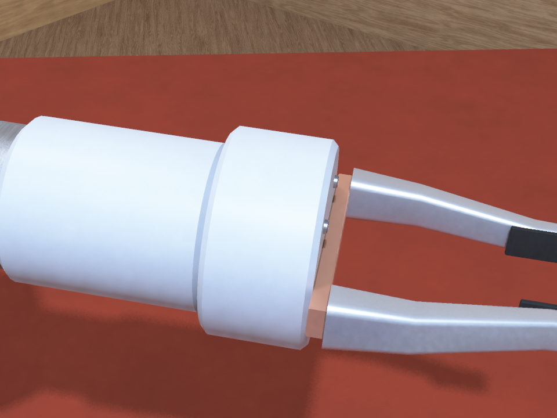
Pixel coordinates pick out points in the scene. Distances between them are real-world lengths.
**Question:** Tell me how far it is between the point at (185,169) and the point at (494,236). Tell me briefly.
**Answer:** It comes to 12.6 centimetres.

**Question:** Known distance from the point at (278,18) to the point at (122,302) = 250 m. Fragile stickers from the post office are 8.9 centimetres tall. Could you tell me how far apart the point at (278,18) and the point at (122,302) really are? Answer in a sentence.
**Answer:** It looks closer to 248.8 centimetres, so I'd double-check that 250 m.

